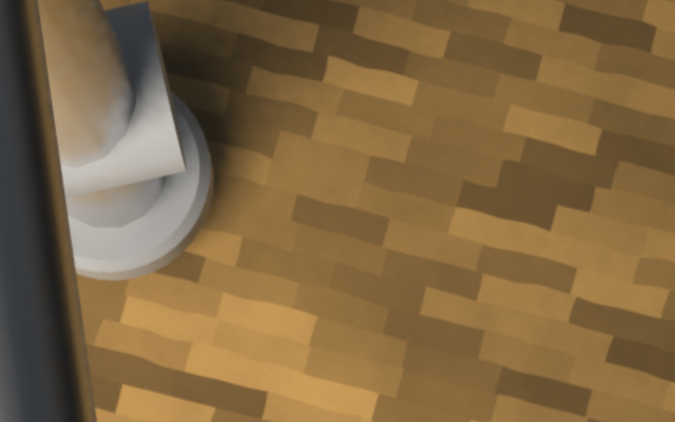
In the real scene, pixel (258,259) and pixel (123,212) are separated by 8.2 centimeters, point to point.
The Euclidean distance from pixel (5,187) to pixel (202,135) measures 57.2 centimeters.
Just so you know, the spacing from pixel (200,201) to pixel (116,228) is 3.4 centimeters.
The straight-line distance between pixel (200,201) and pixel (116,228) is 3.4 centimeters.
